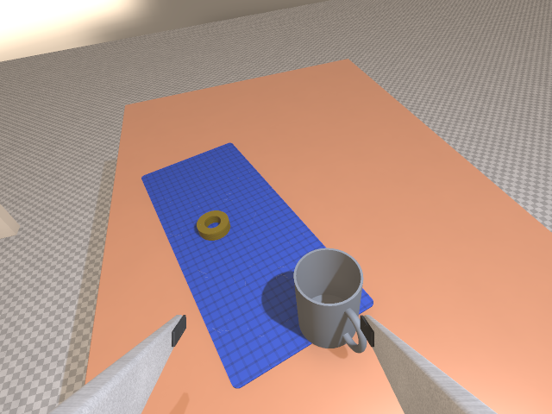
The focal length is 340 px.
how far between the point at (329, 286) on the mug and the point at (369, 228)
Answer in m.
roughly 0.166 metres

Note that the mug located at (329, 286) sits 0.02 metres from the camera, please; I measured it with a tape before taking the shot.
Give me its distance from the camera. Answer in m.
0.02 metres can't be right. It looks like about 0.517 metres.

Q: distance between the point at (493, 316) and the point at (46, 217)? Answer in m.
roughly 2.21 metres

